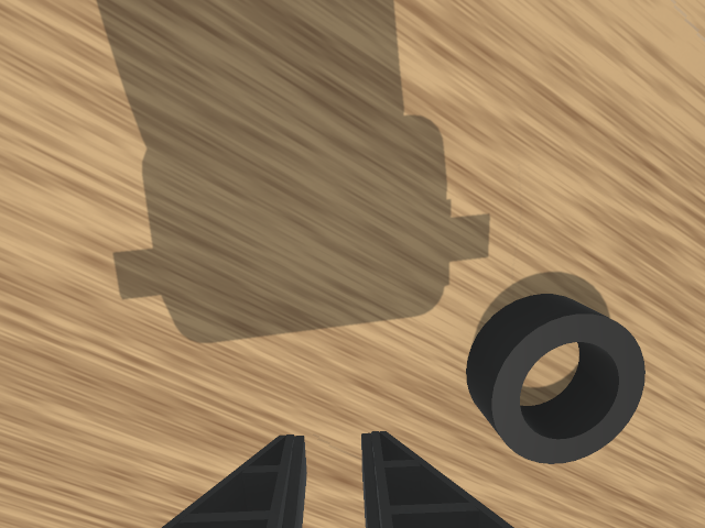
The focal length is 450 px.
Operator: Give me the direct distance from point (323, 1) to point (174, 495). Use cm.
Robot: 15
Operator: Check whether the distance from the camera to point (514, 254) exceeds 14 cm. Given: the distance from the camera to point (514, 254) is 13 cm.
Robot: no
